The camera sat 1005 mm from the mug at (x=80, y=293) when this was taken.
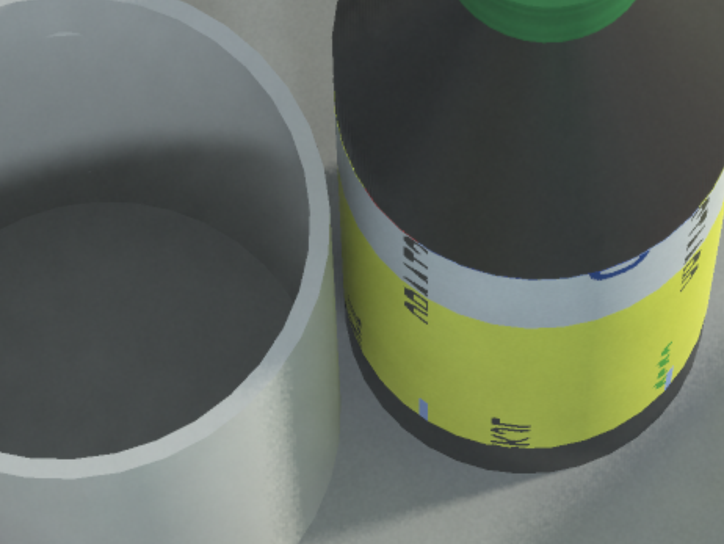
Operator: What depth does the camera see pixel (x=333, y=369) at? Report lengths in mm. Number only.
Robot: 947
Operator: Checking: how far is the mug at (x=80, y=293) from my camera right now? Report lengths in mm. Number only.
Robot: 1005
